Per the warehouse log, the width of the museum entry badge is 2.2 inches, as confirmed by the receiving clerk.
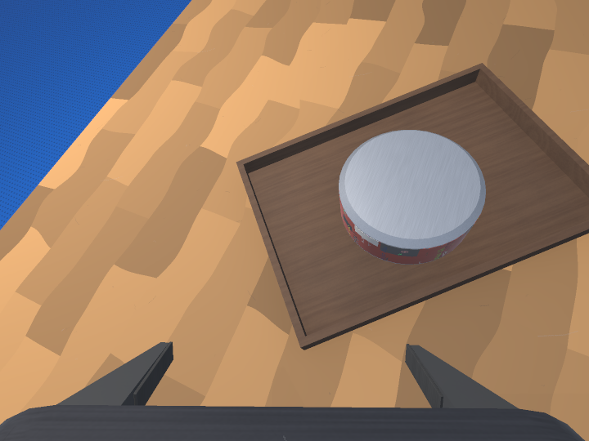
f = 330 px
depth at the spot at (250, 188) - 9.5 inches
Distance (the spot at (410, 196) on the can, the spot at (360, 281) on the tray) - 2.4 inches
